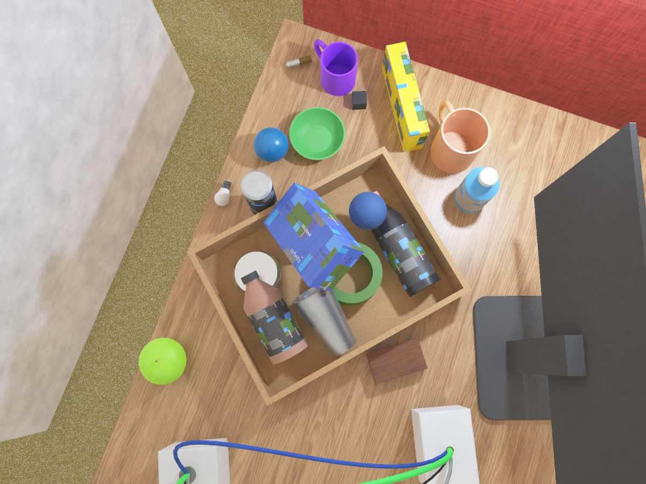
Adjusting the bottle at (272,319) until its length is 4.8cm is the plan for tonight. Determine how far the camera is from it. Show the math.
True span: about 15.8 cm
Opposite edges: (248, 274), (291, 357)
Span in pixels = sqrt((291 - 248)^2 + (357 - 274)^2) = 93 px
Focal length: about 610 px
Depth = focal length * true span / span in pixels = 610 * 15.8 / 93 = 103.6 cm
